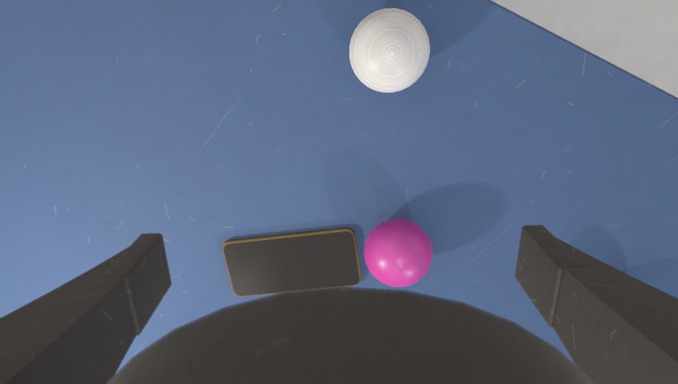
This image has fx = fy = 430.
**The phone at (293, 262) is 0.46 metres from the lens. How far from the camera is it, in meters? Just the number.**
0.46

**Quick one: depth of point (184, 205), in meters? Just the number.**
0.45

